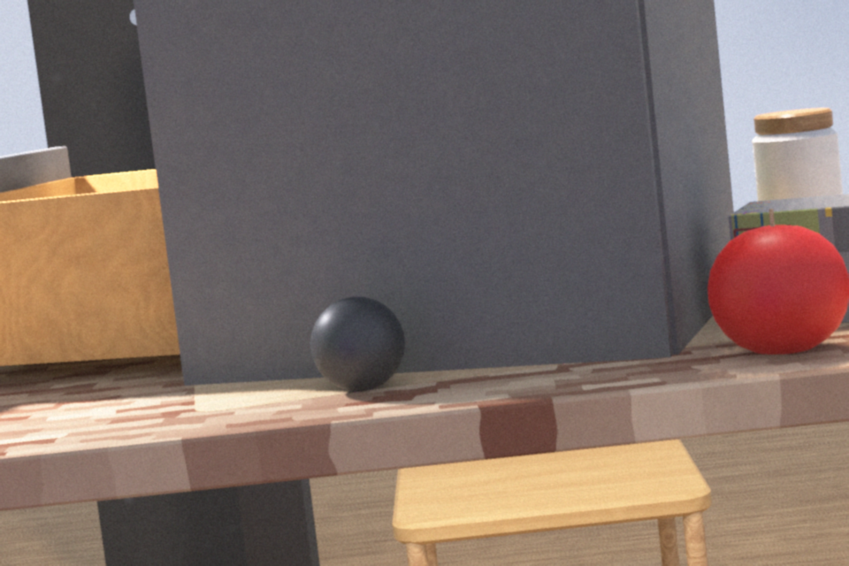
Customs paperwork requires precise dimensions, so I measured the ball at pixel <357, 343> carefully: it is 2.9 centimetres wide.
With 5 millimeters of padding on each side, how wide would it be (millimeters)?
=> 39 millimeters.
